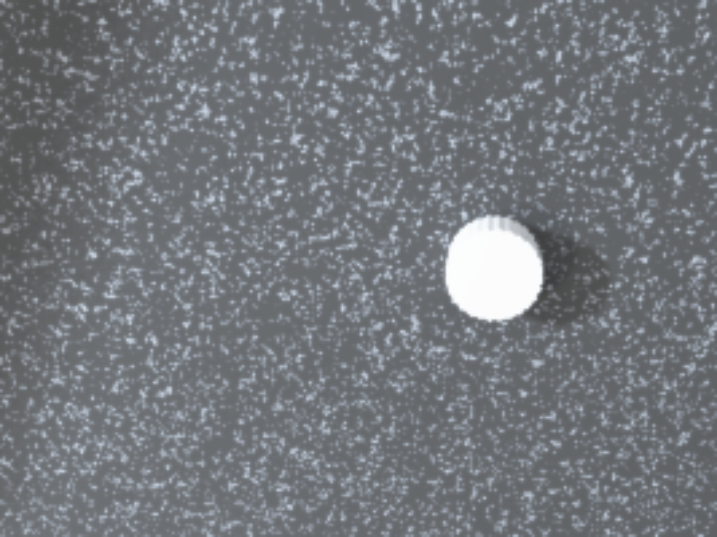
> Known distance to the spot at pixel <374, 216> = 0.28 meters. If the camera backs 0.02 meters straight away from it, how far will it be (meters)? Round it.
0.3 meters
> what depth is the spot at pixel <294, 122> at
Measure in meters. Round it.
About 0.27 meters
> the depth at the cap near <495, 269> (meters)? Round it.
About 0.26 meters
